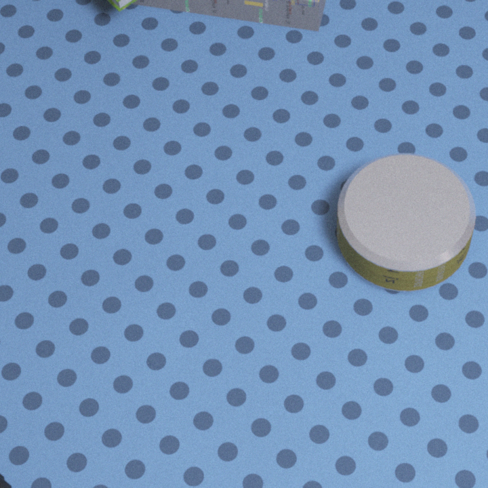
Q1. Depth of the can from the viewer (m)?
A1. The depth is 0.761 metres.

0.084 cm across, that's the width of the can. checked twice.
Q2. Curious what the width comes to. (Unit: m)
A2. Roughly 0.084 metres. The 0.084 cm figure must have the wrong number or unit.

